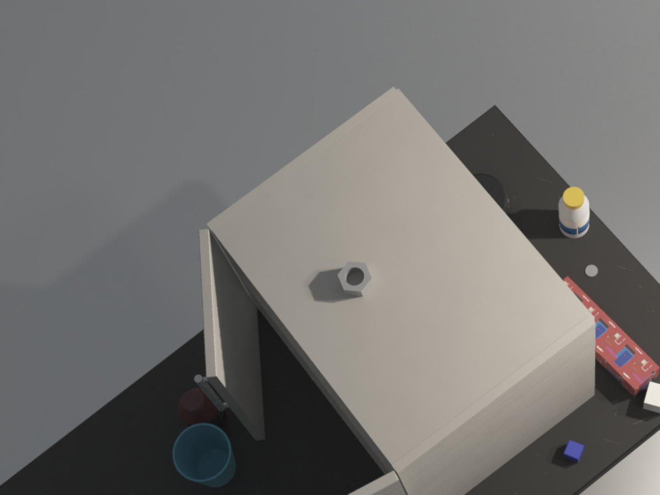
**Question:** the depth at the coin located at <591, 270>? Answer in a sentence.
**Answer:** It's 2.5 metres away.

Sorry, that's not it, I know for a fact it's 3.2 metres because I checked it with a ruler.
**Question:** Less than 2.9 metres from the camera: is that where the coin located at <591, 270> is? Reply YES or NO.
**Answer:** NO

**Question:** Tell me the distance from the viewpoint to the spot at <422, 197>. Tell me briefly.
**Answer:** 2.8 metres from the camera.

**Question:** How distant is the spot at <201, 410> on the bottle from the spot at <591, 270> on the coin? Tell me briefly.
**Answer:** 0.8 metres

